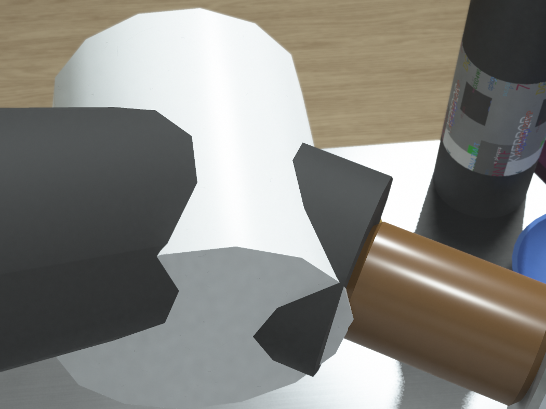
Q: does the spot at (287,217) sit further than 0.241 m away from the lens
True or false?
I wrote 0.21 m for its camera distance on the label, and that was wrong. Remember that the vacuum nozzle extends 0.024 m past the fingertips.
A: True
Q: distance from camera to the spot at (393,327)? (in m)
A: 0.373
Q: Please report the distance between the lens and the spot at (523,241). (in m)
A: 0.597
